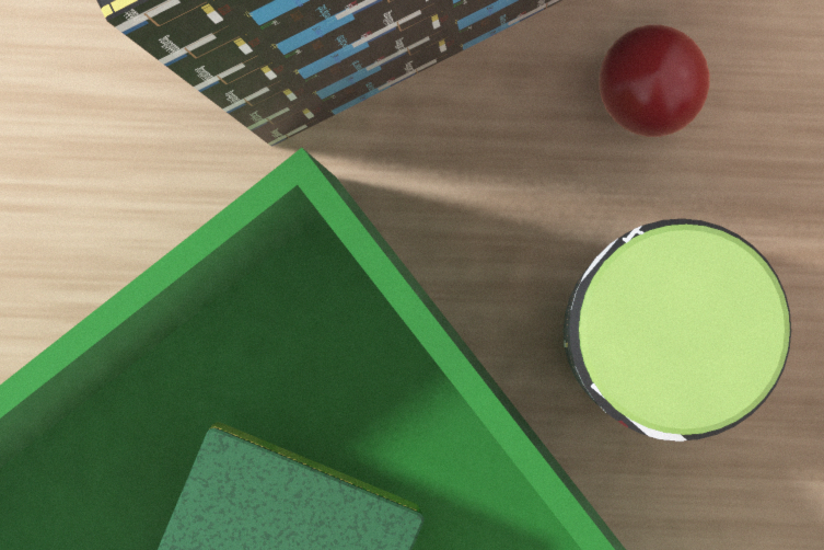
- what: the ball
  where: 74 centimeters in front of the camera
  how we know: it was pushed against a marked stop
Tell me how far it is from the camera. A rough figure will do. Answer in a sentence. That's 74 centimeters.
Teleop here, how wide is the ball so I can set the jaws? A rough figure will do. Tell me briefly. 4 centimeters
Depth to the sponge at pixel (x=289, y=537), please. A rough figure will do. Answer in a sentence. The camera is 73 centimeters from the sponge at pixel (x=289, y=537).
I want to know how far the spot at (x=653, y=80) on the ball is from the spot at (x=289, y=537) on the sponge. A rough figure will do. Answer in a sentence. It comes to 22 centimeters.
